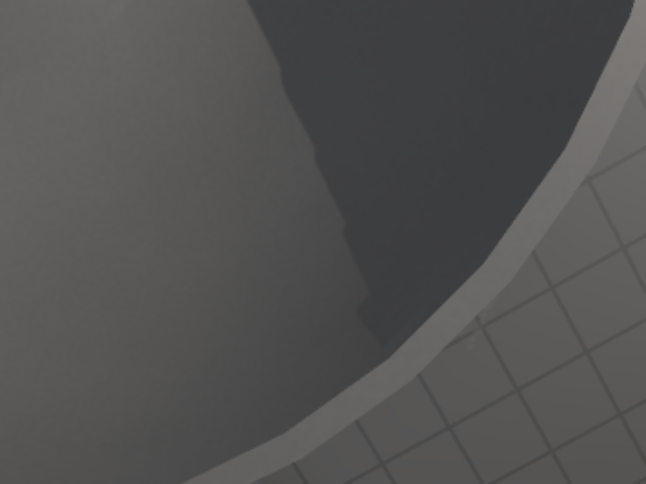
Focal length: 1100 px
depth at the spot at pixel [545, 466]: 155 millimetres
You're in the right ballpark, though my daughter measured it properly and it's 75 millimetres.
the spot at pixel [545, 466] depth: 75 millimetres
